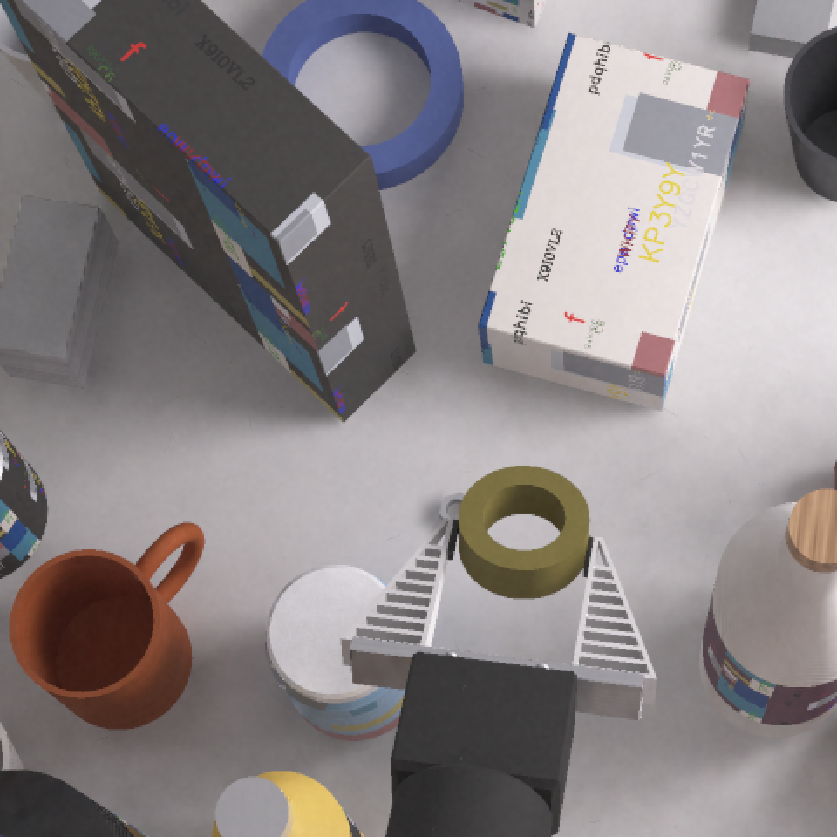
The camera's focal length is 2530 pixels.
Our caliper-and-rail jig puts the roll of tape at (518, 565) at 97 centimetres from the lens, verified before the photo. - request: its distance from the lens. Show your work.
Distance from the camera ≈ 97.0 cm (as stated)
So the depth is 97.0 cm.
